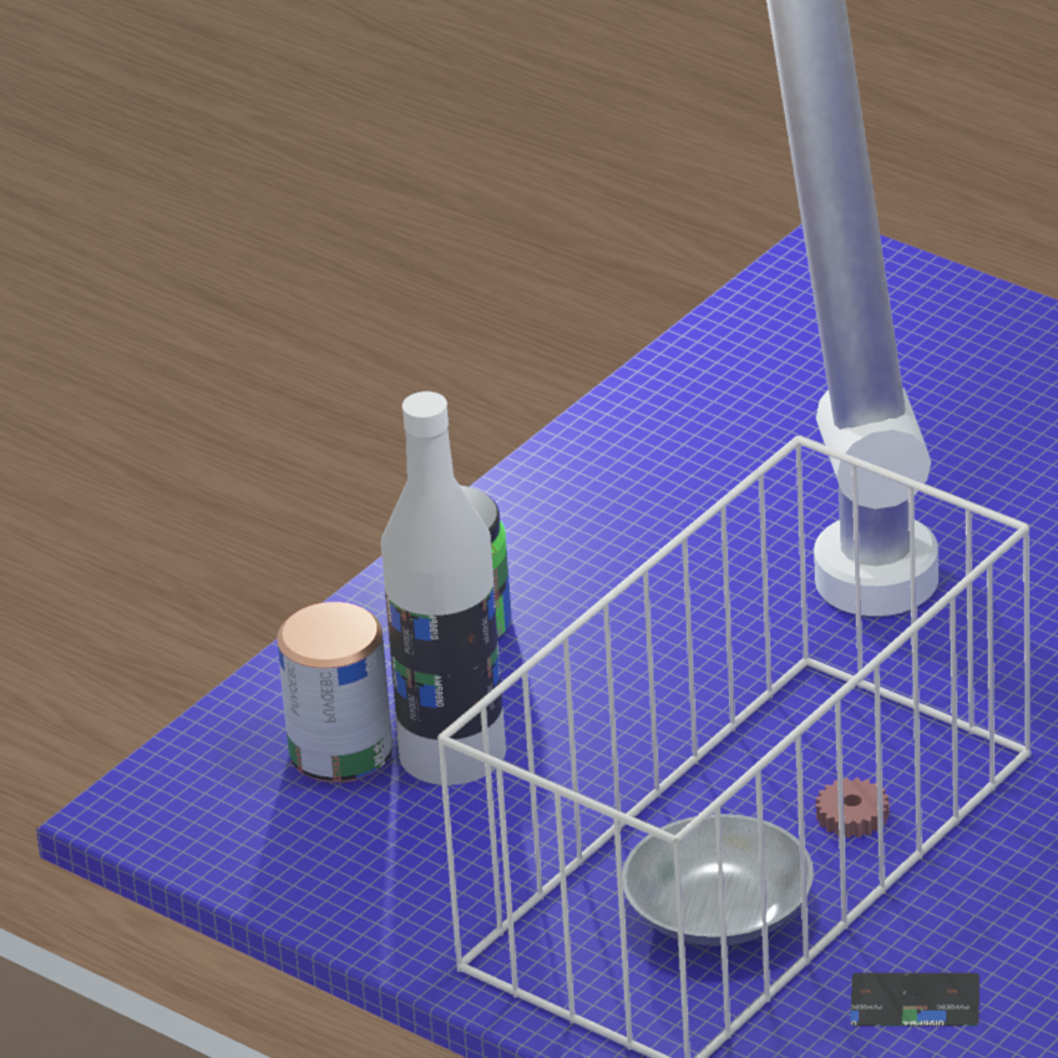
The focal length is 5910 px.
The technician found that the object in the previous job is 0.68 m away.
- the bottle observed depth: 4.08 m
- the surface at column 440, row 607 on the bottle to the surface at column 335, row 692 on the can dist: 0.11 m
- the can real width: 0.07 m
